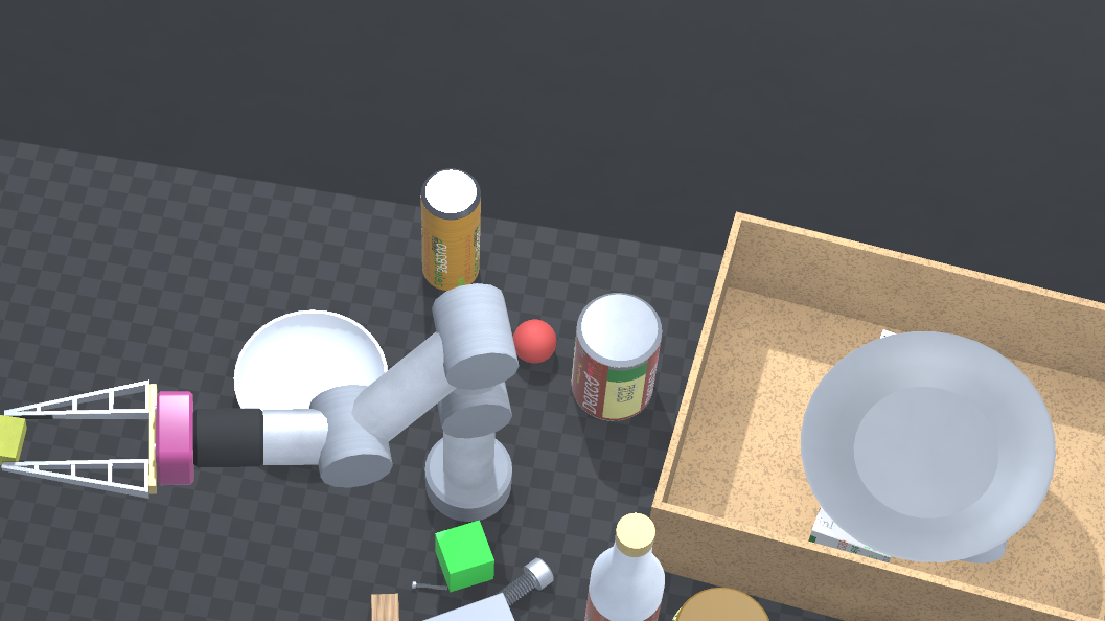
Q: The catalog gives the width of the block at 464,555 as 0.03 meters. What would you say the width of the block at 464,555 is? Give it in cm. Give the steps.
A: Real size = 3.0 cm (given)
No estimate is needed, so the answer is 3.0 cm.
